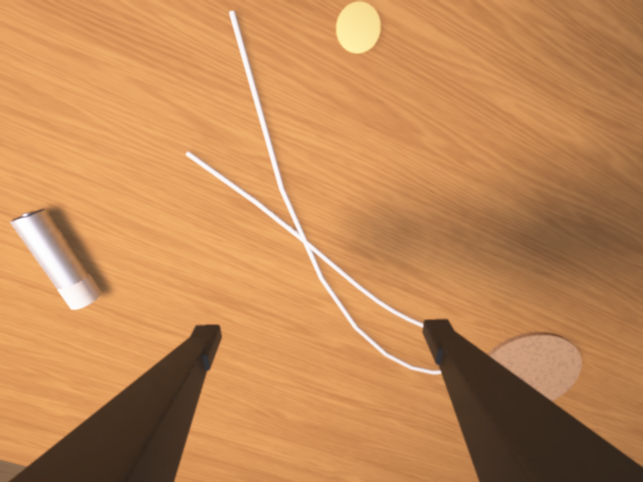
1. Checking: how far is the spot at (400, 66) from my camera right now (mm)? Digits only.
194
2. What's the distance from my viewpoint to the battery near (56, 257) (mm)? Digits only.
226
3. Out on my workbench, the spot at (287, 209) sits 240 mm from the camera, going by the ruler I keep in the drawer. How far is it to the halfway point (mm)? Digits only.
120
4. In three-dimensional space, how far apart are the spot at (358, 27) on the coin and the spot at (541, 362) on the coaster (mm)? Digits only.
300
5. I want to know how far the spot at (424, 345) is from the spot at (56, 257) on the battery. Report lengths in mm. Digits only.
289
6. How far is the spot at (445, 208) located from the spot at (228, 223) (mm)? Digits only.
155
